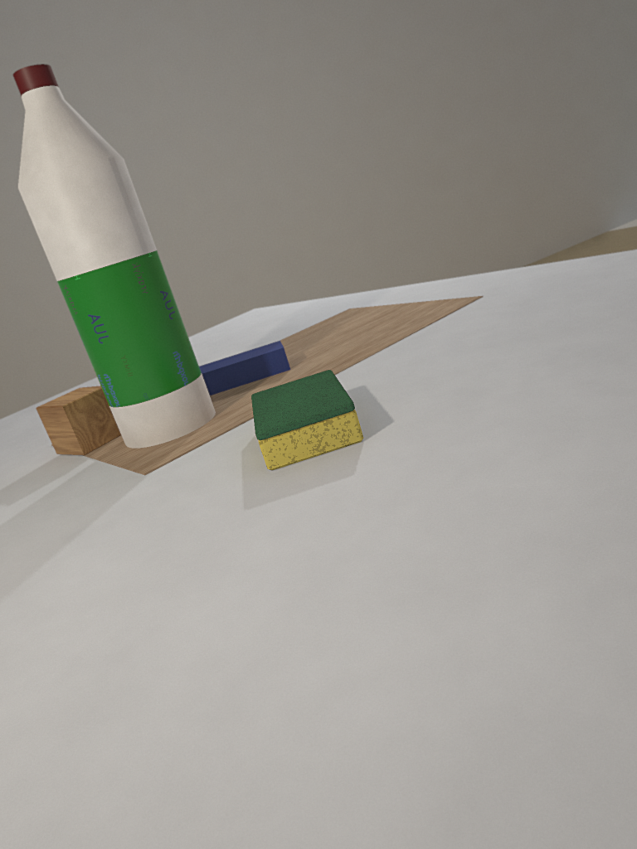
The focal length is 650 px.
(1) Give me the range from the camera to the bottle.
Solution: 0.519 meters
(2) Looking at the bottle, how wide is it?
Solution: 0.086 meters
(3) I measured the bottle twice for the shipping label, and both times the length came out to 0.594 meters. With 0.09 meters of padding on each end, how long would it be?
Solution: 0.774 meters
